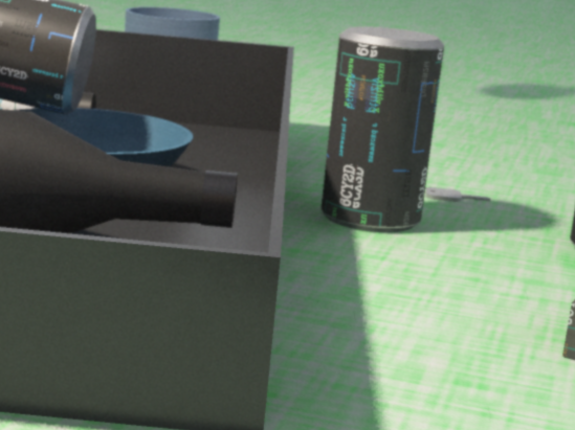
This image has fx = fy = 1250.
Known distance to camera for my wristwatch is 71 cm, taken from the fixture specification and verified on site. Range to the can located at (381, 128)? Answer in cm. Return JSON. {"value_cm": 77.6}
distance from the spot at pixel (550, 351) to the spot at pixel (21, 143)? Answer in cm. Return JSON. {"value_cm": 28.8}
